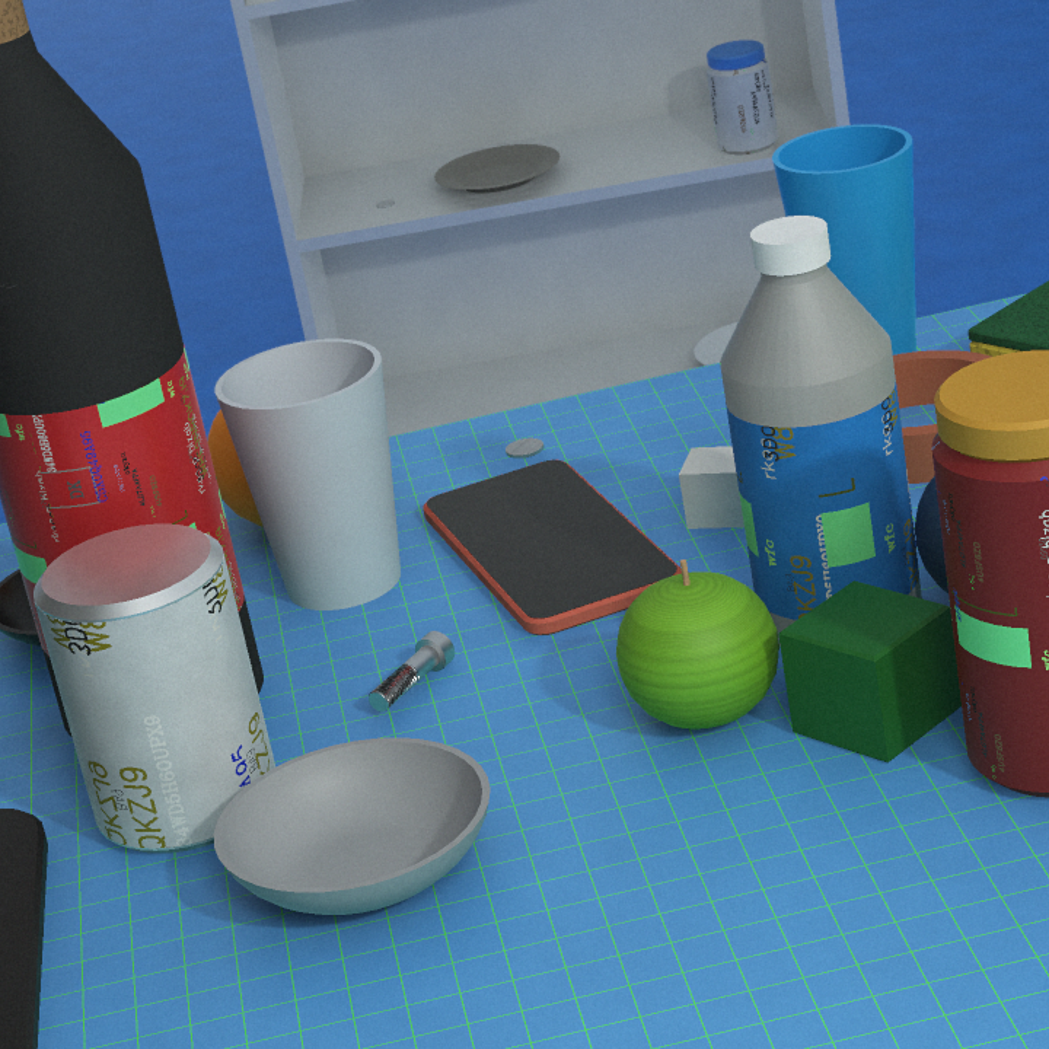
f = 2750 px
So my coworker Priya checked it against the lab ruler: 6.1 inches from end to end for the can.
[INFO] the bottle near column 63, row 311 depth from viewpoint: 51.3 inches.
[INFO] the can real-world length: 6.1 inches.
